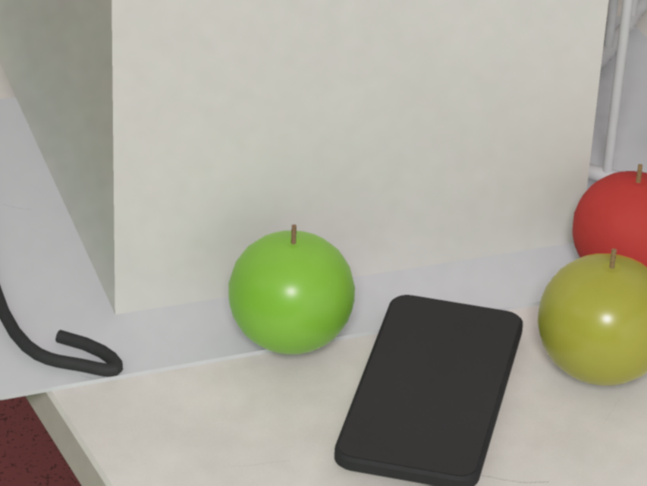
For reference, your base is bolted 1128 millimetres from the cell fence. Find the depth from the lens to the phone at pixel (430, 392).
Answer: about 1150 millimetres
